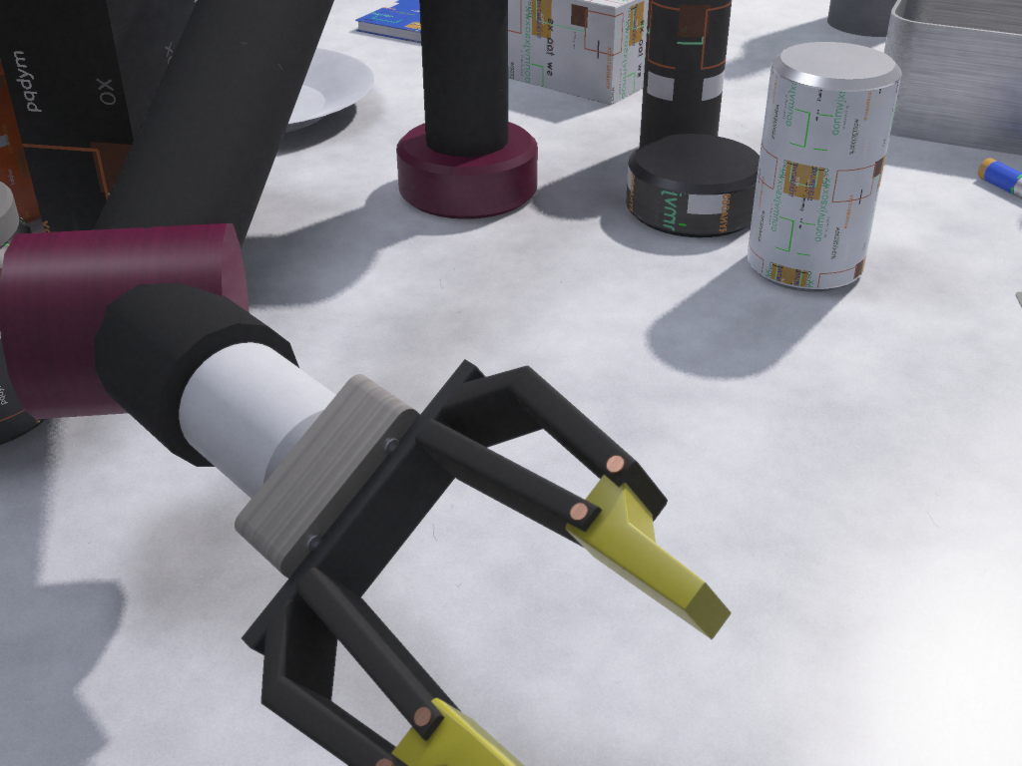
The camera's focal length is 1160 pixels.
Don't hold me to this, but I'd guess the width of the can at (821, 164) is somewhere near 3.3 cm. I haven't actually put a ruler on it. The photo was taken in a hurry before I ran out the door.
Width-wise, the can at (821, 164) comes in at 6.4 cm.
